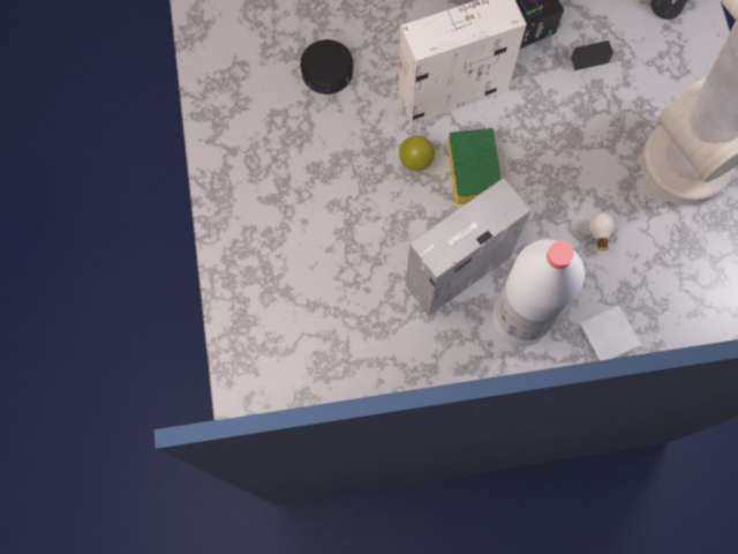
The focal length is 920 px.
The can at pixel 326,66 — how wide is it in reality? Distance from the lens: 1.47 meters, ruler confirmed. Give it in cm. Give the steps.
Distance ≈ 147.0 cm (from the question)
Endpoints: (301, 66), (352, 66)
Apparent size = 352 − 301 = 51 px
True size = distance × apparent size / focal length = 147.0 × 51 / 920 = 8.1 cm
